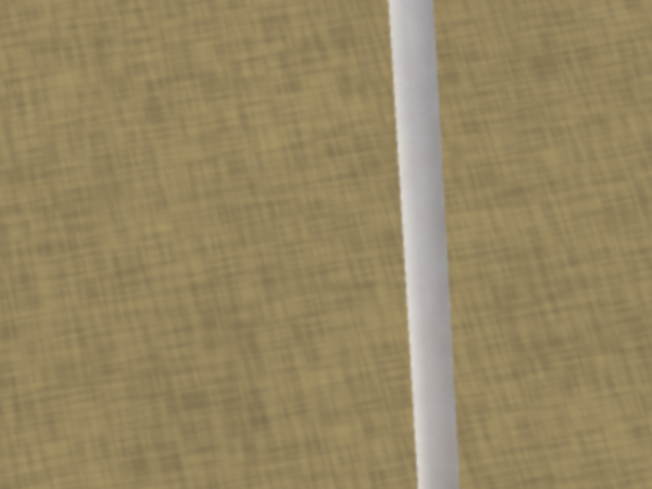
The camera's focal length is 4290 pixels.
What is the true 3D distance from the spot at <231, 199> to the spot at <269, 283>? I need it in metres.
0.033 m

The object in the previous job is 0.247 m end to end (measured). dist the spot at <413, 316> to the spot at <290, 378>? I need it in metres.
0.414 m

